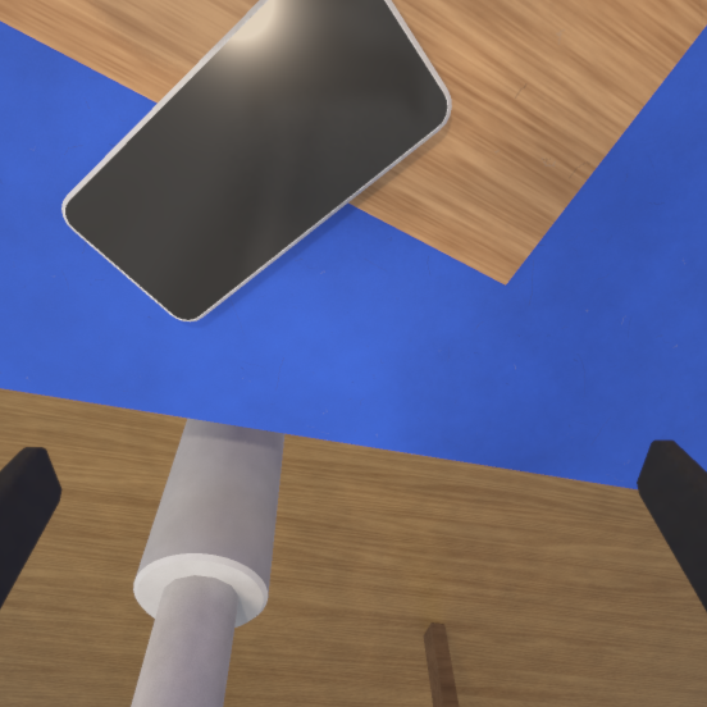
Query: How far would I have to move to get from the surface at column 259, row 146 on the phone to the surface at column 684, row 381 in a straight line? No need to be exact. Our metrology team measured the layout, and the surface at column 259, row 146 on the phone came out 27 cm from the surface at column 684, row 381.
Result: 27 cm
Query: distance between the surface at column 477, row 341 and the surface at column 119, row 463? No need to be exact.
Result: approx. 115 cm
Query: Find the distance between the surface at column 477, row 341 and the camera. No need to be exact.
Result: approx. 30 cm
